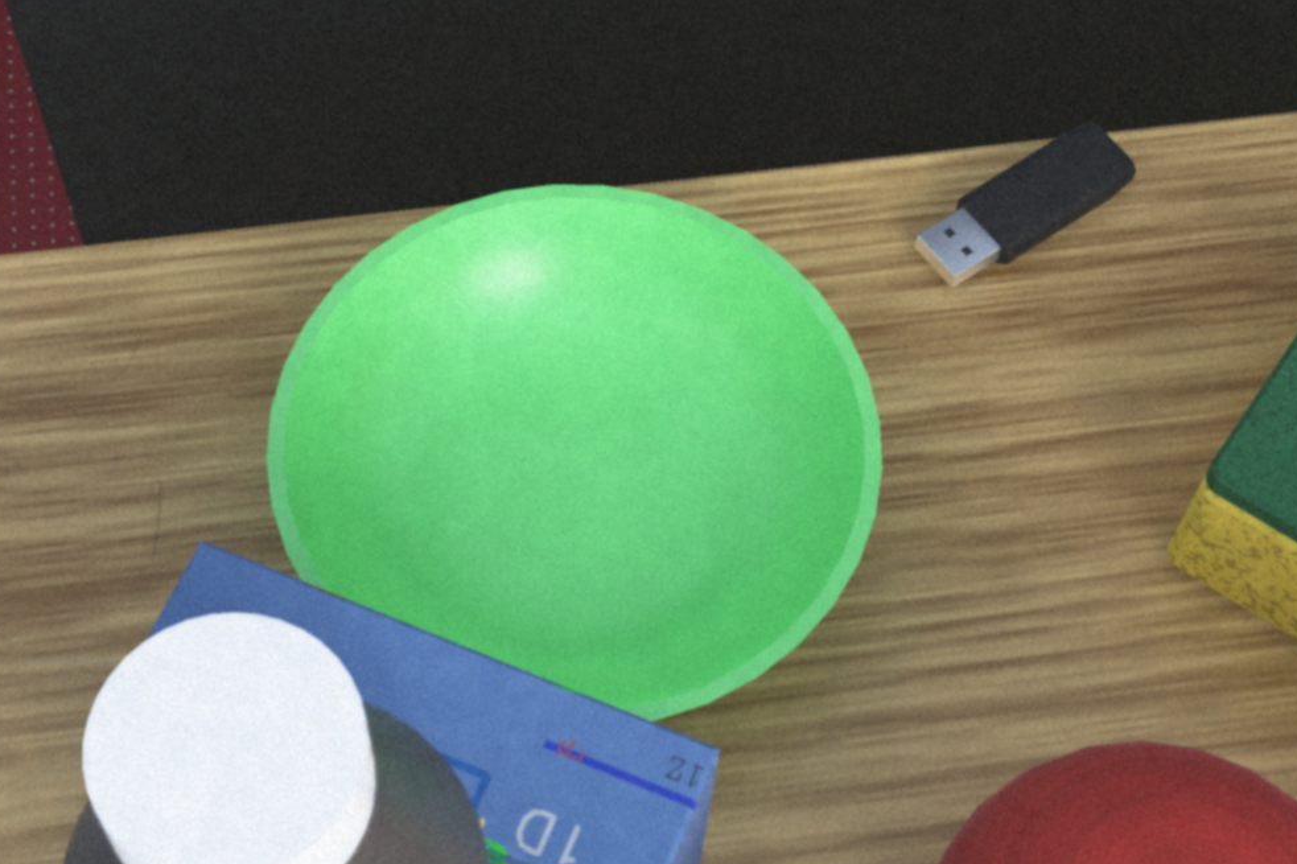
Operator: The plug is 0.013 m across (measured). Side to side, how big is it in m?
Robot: 0.013 m
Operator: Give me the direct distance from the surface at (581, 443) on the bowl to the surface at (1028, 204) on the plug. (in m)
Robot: roughly 0.081 m
